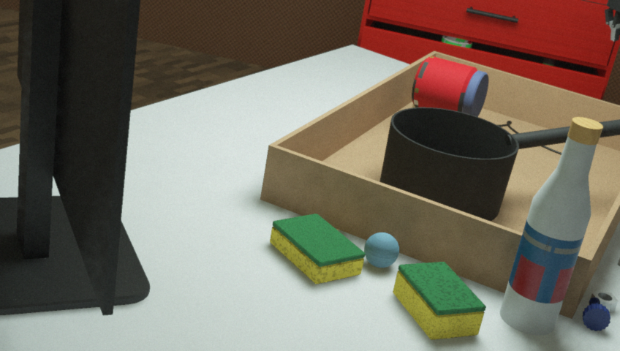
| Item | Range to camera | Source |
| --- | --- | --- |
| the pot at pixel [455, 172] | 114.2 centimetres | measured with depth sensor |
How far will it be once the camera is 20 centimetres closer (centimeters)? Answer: 94.2 centimetres.
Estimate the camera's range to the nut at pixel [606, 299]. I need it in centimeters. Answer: 105.6 centimetres.
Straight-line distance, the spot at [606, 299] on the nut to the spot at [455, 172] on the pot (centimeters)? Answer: 23.2 centimetres.
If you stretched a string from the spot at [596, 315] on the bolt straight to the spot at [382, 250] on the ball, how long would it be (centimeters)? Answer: 24 centimetres.
